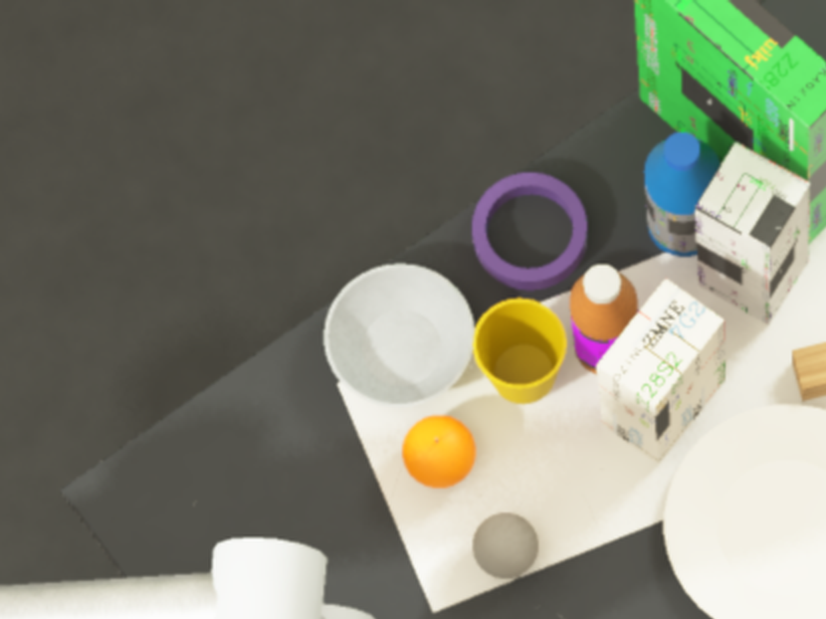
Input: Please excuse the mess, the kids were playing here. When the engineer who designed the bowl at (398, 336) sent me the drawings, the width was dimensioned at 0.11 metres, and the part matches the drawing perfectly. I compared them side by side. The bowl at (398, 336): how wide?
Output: 0.11 metres.
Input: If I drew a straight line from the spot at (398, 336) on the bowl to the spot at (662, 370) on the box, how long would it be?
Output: 0.26 metres.
